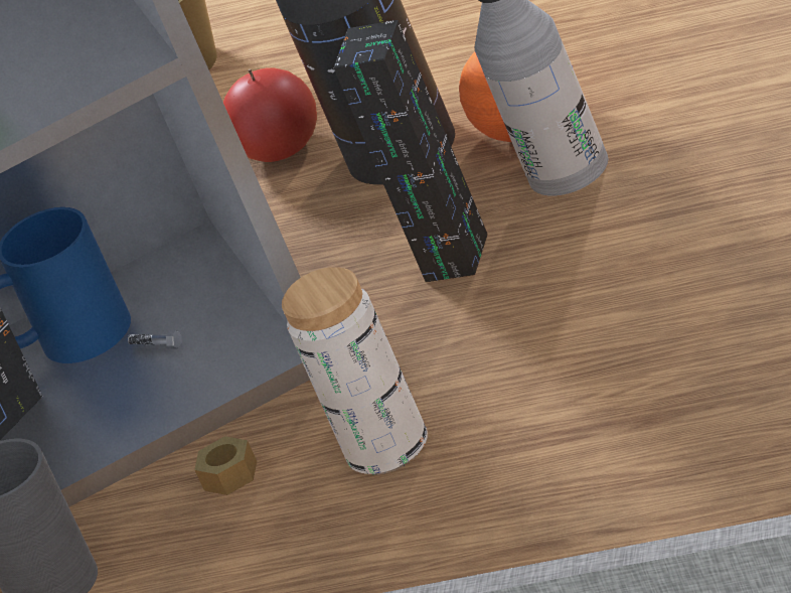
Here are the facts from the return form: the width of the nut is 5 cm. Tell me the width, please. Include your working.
Real size ≈ 5.0 cm, as given
So the width is 5.0 cm.
